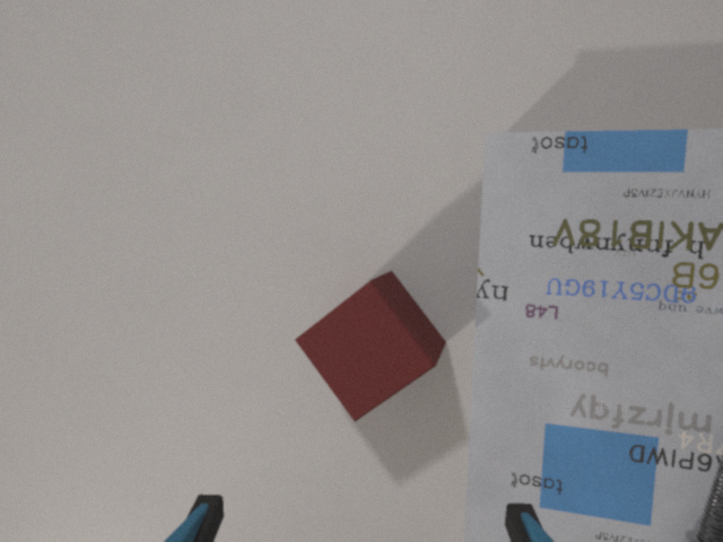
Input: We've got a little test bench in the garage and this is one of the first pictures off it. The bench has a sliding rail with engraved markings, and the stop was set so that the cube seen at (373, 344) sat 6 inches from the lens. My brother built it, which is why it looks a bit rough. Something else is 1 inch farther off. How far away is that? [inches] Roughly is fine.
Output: 7 inches
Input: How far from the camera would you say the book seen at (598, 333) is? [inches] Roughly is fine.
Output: Around 6 inches
